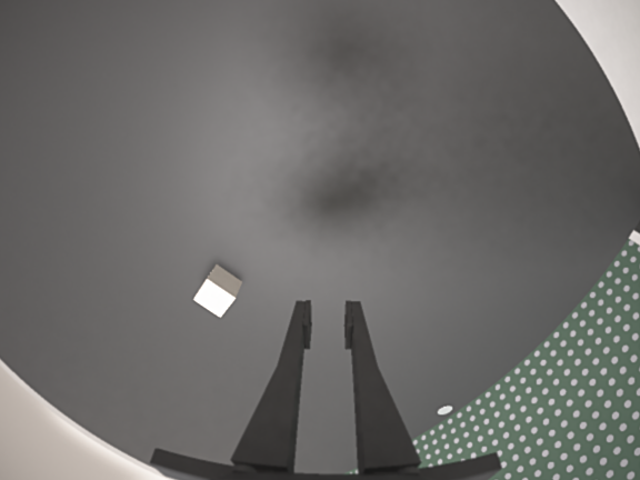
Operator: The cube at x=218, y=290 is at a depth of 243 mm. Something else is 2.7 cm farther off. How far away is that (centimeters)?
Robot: 27 cm
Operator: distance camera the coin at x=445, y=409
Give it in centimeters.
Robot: approx. 36.7 cm
